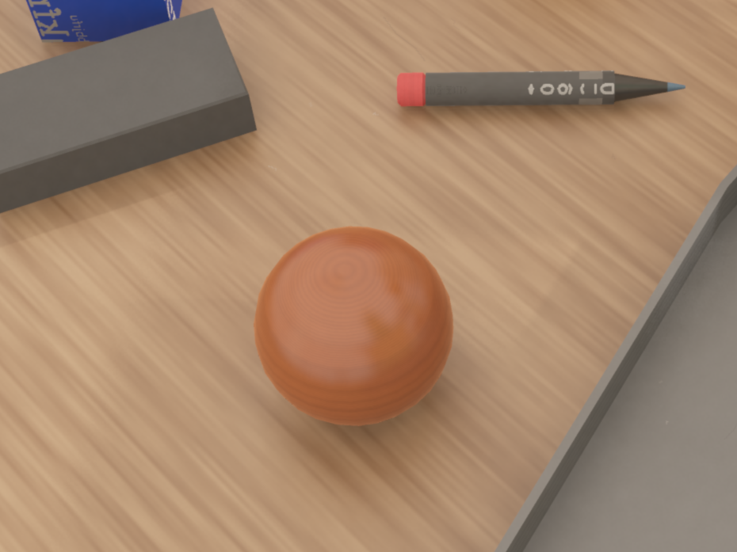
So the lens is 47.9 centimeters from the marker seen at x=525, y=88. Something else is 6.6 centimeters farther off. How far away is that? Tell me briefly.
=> It works out to 54.5 centimeters.
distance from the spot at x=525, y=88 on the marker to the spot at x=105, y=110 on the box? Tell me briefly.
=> I get 13.7 centimeters.
